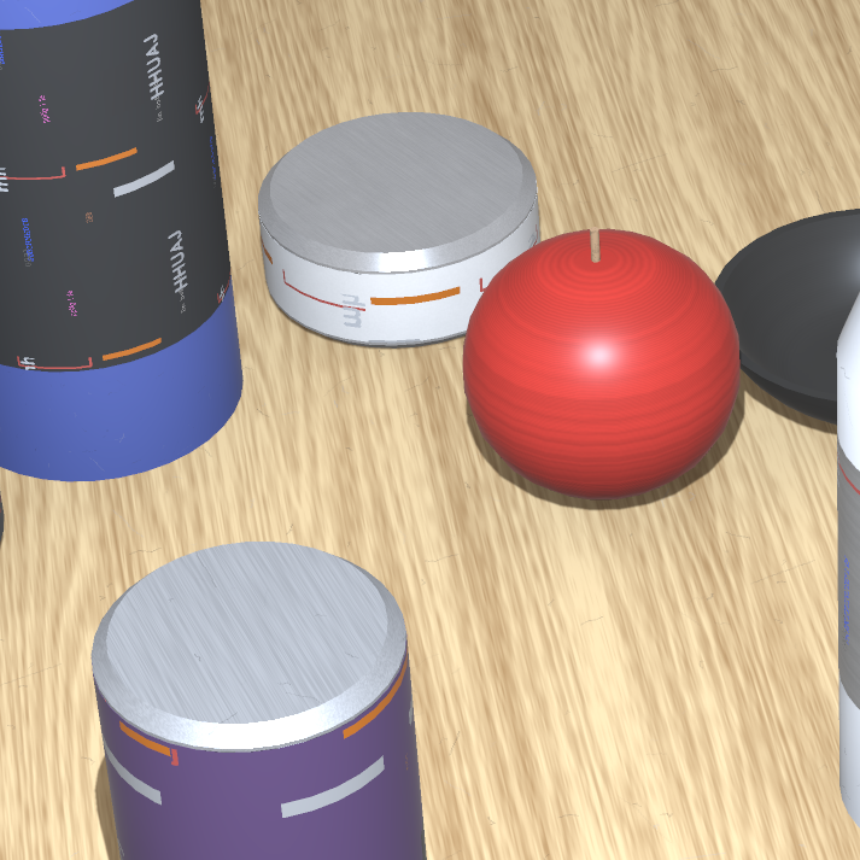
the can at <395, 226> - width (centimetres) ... 8
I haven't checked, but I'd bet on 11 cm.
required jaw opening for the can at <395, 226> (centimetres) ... 8
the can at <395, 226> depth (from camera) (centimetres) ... 119
